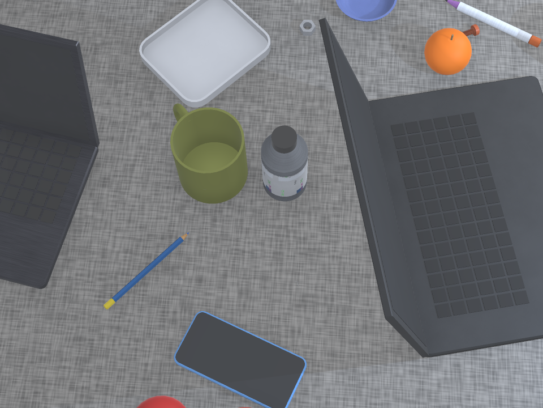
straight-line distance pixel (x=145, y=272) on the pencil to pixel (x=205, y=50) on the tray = 32.9 cm
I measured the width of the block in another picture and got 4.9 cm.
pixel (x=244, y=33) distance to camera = 122.7 cm
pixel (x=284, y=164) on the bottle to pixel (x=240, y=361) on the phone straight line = 23.7 cm
